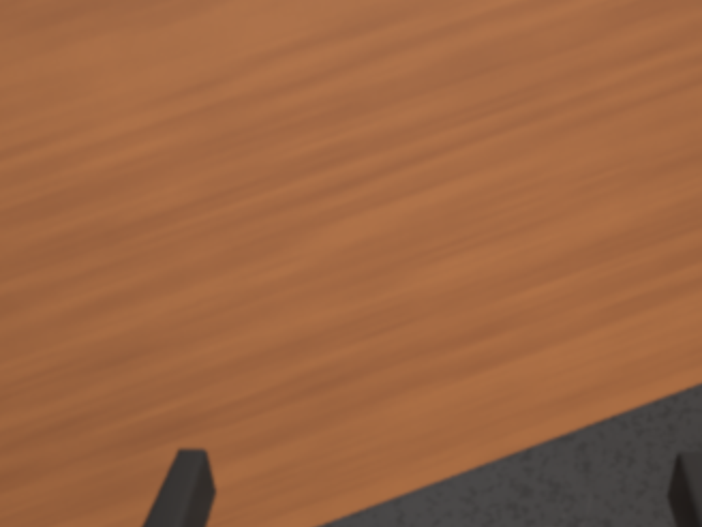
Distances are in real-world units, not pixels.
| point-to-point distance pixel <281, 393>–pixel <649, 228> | 3.6 inches |
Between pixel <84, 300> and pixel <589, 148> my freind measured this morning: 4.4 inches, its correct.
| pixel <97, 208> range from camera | 6.6 inches |
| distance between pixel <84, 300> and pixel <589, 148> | 4.4 inches |
